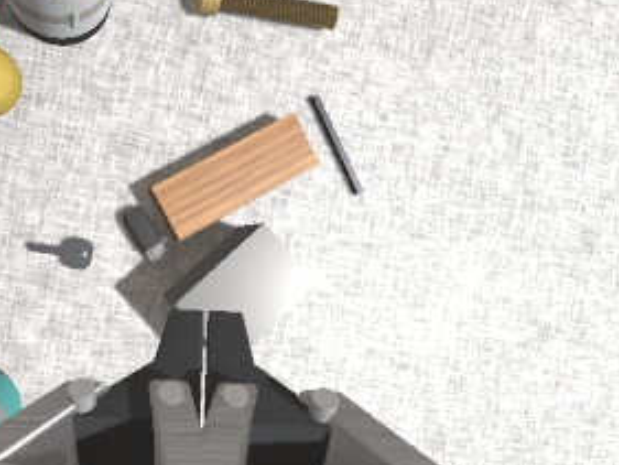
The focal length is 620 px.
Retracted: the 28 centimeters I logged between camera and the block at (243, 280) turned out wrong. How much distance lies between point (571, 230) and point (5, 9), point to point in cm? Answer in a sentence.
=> The distance is about 42.3 centimeters.
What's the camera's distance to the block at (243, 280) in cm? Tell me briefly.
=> Depth: 34.7 centimeters.
